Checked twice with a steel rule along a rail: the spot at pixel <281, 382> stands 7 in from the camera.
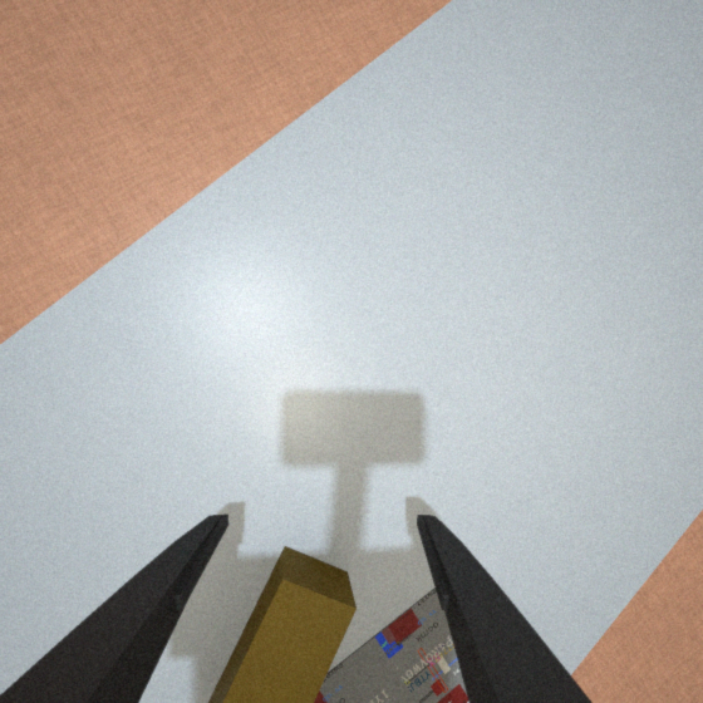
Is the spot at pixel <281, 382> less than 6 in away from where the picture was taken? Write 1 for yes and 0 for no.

0

